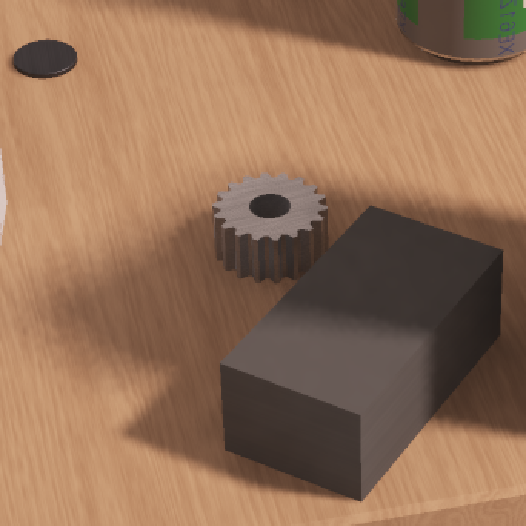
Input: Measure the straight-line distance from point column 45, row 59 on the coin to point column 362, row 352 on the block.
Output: 21.6 cm
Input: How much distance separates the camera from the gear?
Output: 74.4 cm
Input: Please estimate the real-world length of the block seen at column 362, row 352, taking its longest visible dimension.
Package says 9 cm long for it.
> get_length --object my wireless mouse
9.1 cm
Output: 9 cm
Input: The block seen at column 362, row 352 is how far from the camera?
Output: 69.7 cm
